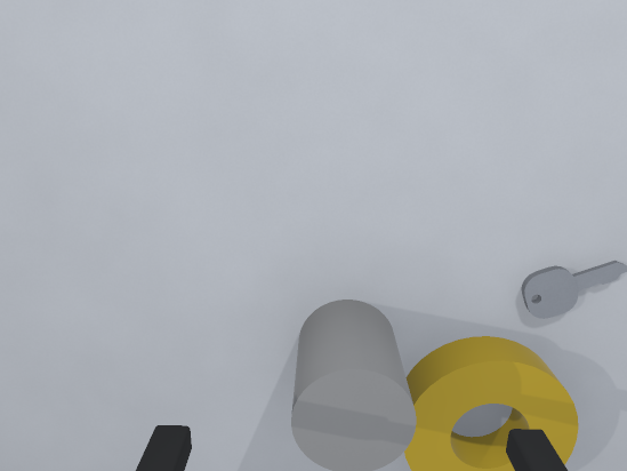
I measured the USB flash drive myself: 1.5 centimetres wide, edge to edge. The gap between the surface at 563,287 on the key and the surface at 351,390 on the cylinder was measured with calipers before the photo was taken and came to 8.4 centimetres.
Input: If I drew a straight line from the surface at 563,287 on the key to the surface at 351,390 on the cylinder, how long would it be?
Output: 8.4 centimetres
